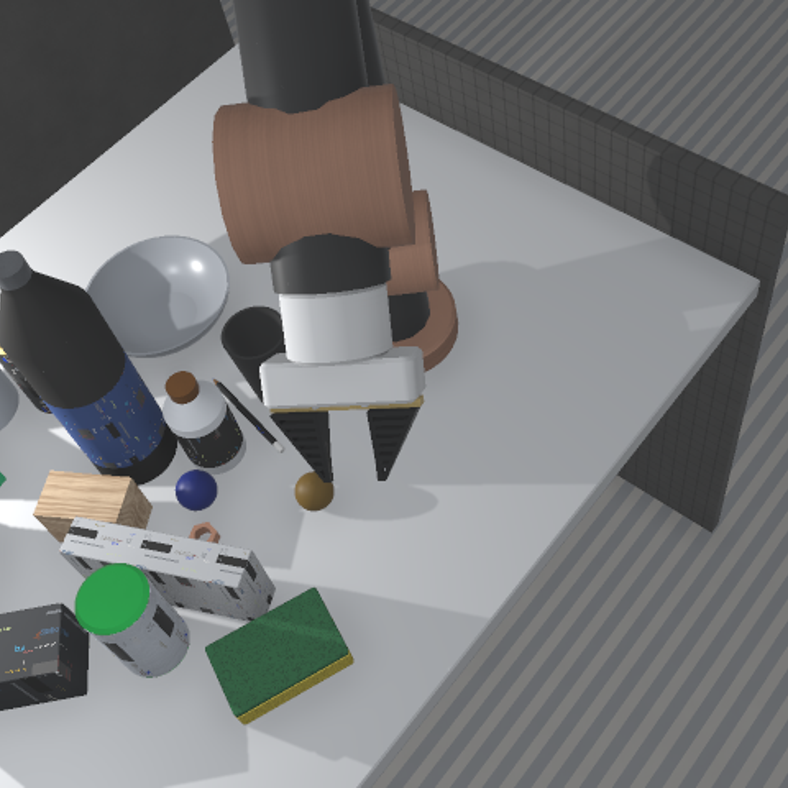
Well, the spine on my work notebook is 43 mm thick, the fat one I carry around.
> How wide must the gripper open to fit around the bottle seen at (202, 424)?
My estimate is 59 mm.
